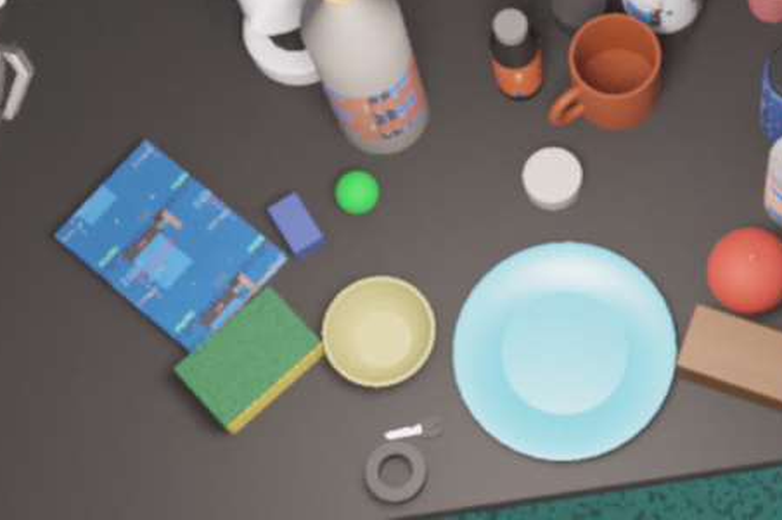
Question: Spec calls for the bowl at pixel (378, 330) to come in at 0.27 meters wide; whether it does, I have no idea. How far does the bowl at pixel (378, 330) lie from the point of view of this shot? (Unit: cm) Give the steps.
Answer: Actual span ≈ 10.0 cm
Edges: (324, 330), (433, 330)
Span in pixels = 433 − 324 = 109 px
Focal length ≈ 2190 px
Distance = focal length × actual span ÷ span in pixels = 2190 × 10.0 ÷ 109 = 200.9 cm
